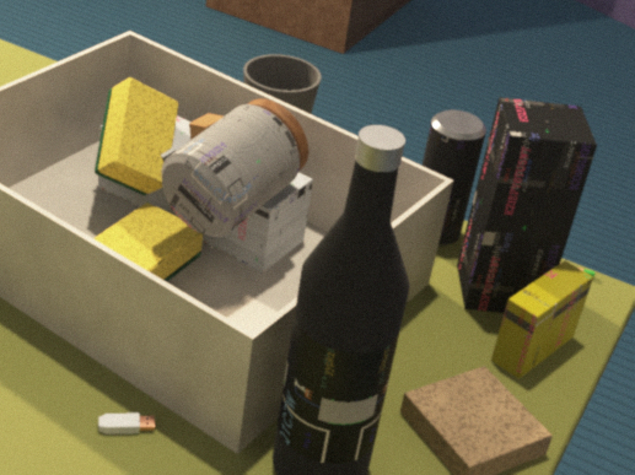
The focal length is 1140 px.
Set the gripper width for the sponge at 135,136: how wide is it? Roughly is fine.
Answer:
Roughly 7 cm
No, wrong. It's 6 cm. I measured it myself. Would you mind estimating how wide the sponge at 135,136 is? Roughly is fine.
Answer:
6 cm
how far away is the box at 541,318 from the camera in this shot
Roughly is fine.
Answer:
Roughly 83 cm
